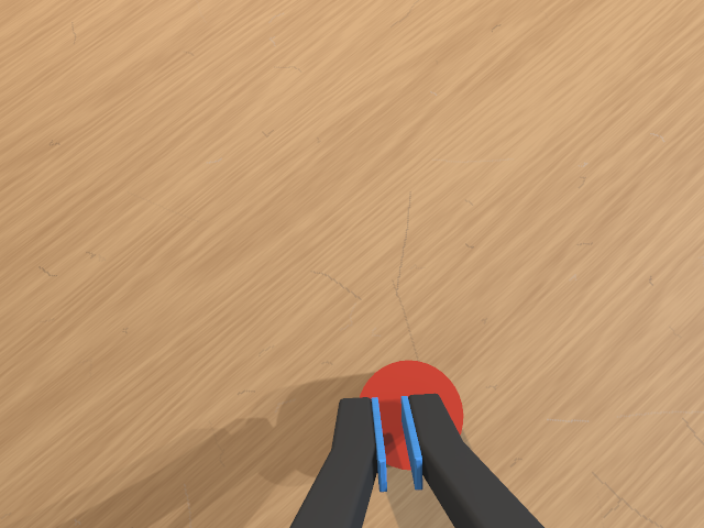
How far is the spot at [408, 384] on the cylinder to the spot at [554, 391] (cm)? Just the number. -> 6.2
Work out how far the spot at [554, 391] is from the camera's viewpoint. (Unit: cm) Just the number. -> 20.1
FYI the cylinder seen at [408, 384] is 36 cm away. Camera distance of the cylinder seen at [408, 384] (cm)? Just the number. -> 36
